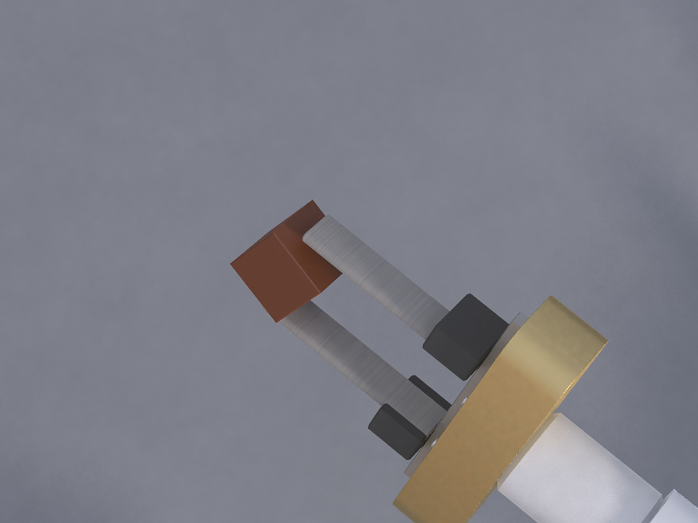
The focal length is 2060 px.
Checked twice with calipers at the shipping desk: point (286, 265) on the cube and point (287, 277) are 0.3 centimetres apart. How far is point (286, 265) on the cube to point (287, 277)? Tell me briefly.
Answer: The segment joining point (286, 265) on the cube and point (287, 277) has a length of 0.3 centimetres.
